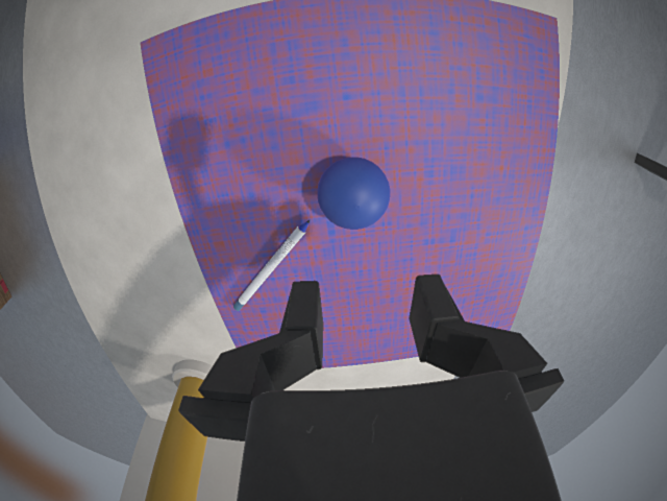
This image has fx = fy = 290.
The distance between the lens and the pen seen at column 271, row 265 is 0.281 m.
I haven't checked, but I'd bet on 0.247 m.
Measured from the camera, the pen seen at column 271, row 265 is 0.281 m away.
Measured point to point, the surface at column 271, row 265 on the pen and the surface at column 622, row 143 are 1.455 m apart.
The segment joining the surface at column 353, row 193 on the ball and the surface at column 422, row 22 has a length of 0.155 m.
